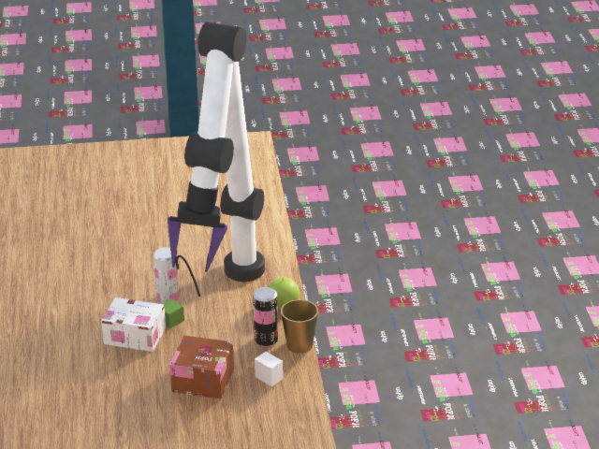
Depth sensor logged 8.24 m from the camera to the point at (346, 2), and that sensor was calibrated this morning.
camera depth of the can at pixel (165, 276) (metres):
4.11
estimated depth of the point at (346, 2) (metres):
8.24
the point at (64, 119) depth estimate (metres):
7.18
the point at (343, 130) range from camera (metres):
7.07
